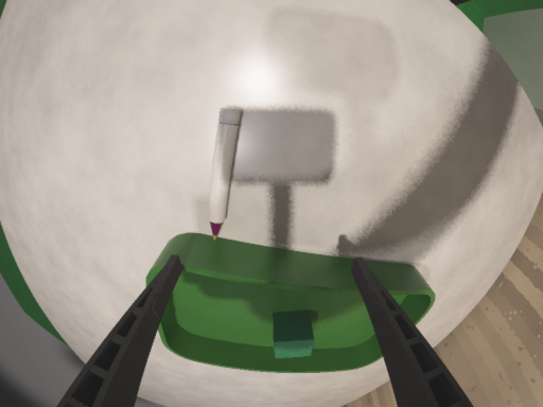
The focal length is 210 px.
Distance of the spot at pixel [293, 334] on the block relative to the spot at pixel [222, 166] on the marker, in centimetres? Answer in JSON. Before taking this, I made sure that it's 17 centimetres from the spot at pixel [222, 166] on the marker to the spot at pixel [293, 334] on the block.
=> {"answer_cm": 17}
